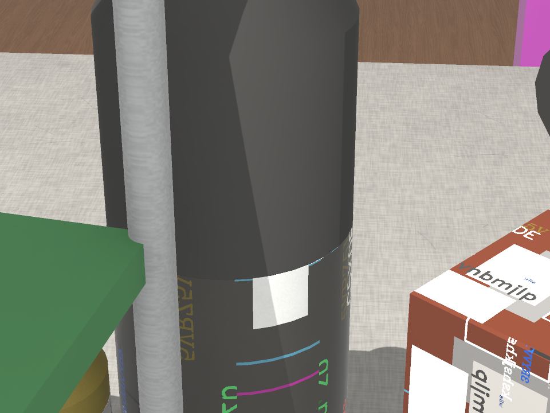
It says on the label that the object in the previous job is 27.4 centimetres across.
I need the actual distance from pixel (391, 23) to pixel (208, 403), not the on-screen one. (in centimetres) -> 285.7 centimetres.
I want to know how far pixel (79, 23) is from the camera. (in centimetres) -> 321.7 centimetres.
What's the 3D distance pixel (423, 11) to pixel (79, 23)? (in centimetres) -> 90.3 centimetres.
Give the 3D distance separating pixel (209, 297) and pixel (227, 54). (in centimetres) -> 8.6 centimetres.
